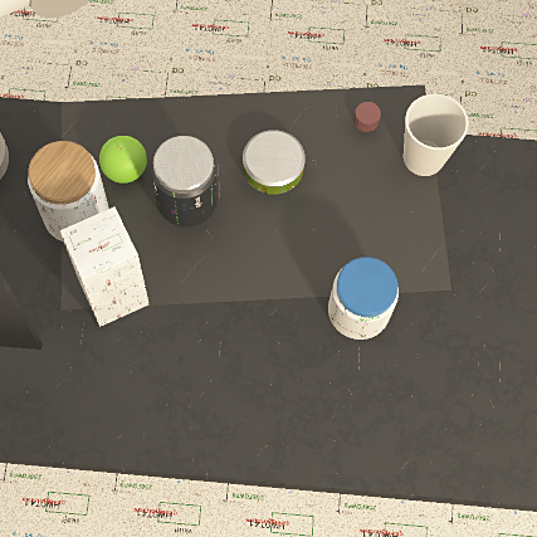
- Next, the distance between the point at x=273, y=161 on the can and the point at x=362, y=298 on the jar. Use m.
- Straight-line distance, the point at x=273, y=161 on the can to the point at x=362, y=298 on the jar: 0.25 m.
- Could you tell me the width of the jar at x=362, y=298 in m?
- The jar at x=362, y=298 measures 0.08 m across.
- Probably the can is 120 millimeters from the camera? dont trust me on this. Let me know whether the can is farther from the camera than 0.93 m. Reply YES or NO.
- YES
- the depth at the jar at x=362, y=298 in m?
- The jar at x=362, y=298 sits 1.36 m from the camera.
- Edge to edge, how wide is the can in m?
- The can has a width of 0.08 m.
